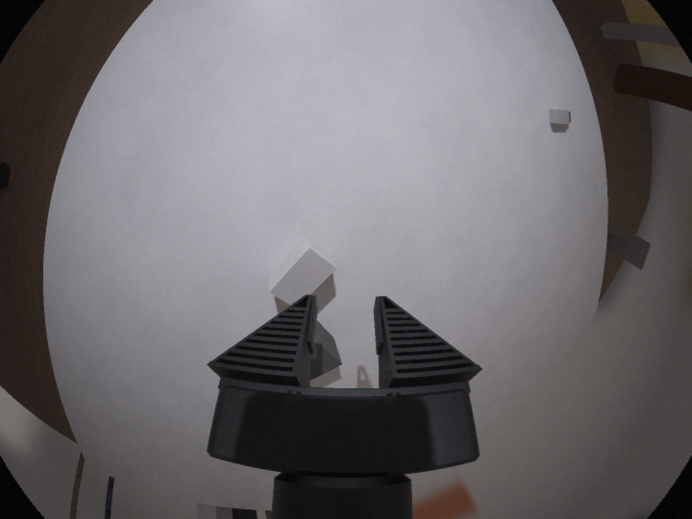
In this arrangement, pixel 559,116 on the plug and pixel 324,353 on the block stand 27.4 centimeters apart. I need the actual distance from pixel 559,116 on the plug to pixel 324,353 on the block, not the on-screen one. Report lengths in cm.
Straight line: 27.4 cm.
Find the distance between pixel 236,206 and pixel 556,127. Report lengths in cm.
Straight line: 26.8 cm.
